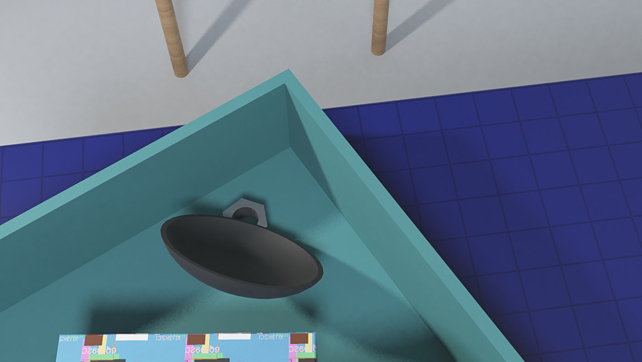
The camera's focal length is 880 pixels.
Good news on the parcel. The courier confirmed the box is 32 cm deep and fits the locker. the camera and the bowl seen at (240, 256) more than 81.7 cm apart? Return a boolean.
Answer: False
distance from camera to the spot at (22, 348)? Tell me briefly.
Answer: It's 51.8 cm away.
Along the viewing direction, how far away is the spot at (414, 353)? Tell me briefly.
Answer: Close to 51.3 cm.
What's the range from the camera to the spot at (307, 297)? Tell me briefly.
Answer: Close to 53.1 cm.
